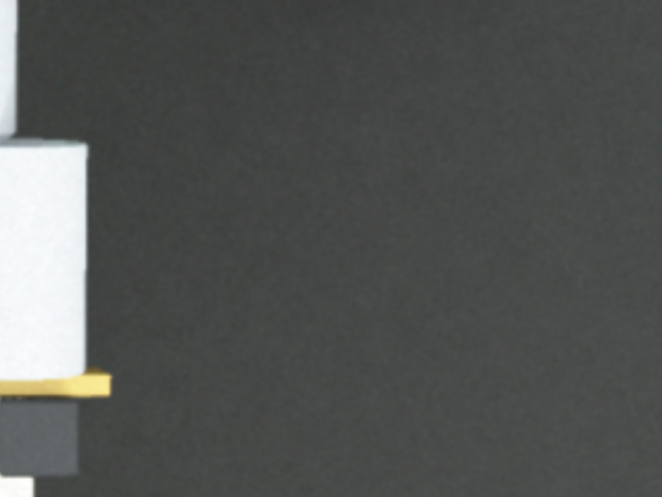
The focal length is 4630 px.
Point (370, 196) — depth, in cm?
135.5 centimeters

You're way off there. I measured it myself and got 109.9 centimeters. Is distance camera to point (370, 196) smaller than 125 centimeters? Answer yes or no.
Yes

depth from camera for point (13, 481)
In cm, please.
97.8 centimeters

